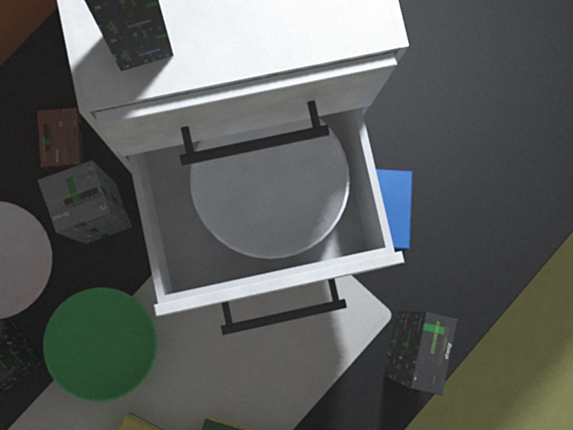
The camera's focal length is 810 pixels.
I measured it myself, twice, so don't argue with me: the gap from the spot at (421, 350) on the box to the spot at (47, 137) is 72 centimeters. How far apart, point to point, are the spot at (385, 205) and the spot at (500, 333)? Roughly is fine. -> roughly 119 centimeters
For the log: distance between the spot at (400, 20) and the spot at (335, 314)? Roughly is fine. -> roughly 67 centimeters
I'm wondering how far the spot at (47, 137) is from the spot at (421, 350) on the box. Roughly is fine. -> 72 centimeters
